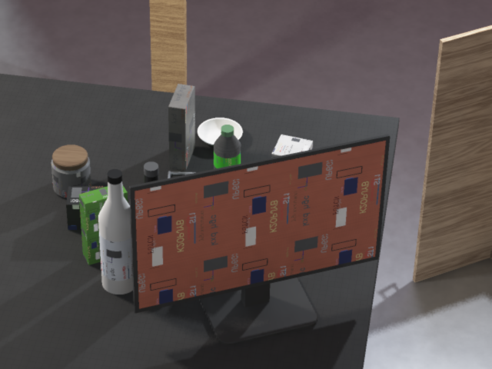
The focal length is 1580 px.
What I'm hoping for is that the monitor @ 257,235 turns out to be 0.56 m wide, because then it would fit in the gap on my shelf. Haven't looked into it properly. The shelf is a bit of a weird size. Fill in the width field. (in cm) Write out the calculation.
Depth ~ 321.5 cm
Endpoints: (132, 275), (382, 225)
Size in pixels = sqrt((382 - 132)**2 + (275 - 225)**2) = 255 px
Actual size = depth * size in pixels / focal length = 321.5 * 255 / 1580 = 51.9 cm
